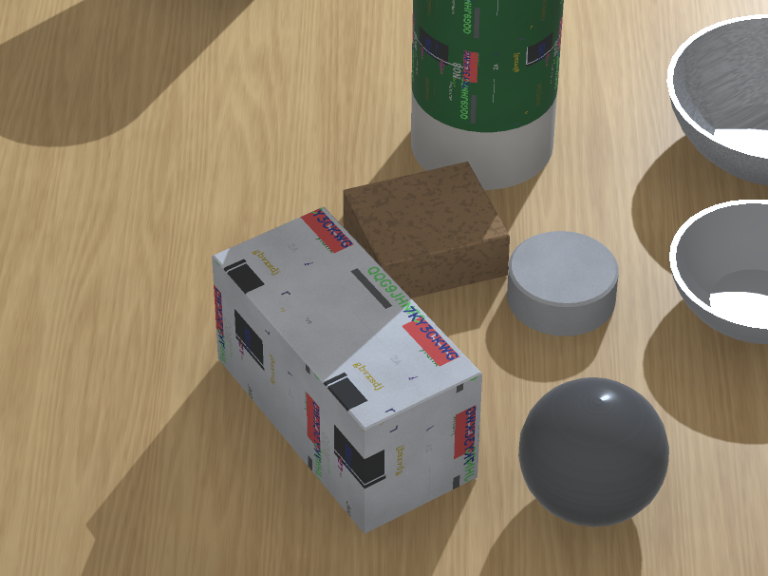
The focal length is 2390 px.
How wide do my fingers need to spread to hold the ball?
65 mm

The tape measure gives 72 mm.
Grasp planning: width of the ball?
72 mm

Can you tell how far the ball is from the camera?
1147 mm

